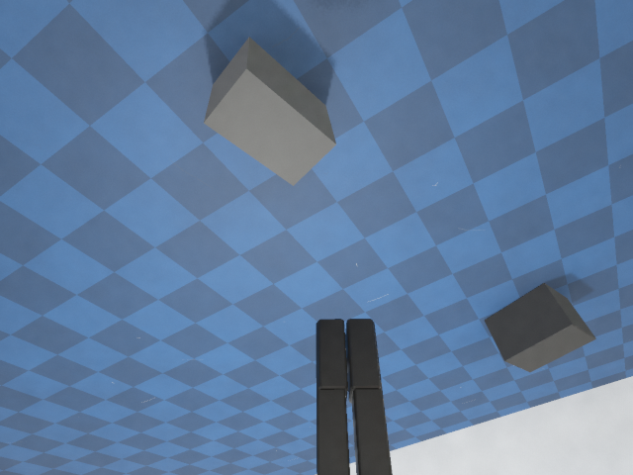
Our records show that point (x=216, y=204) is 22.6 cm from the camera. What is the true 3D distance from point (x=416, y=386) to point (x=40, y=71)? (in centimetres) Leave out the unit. 41
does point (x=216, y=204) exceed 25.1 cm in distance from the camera no
